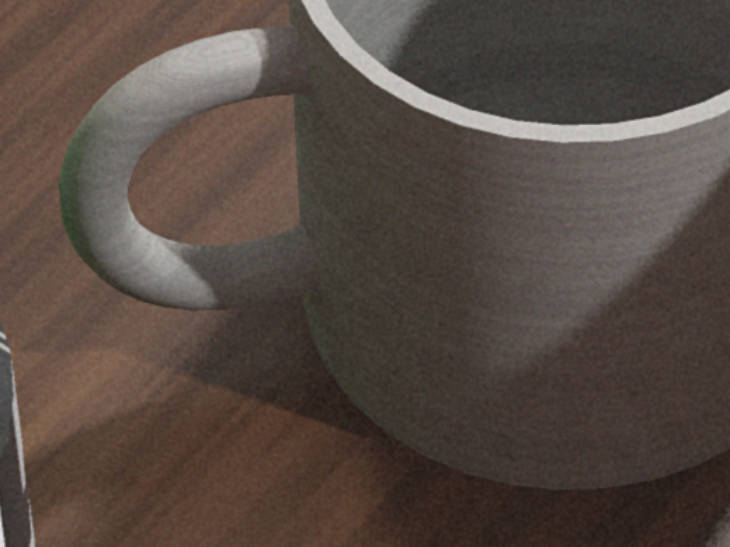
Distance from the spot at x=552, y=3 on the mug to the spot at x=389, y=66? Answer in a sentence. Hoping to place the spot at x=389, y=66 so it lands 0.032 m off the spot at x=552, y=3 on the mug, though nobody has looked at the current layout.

A string stretched from the spot at x=552, y=3 on the mug to the spot at x=389, y=66 would measure 0.028 m.

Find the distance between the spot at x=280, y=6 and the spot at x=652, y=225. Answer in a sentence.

Going straight from the spot at x=280, y=6 to the spot at x=652, y=225 covers 0.127 m.

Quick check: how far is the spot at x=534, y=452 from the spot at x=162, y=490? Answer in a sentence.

Measured point to point, the spot at x=534, y=452 and the spot at x=162, y=490 are 0.056 m apart.

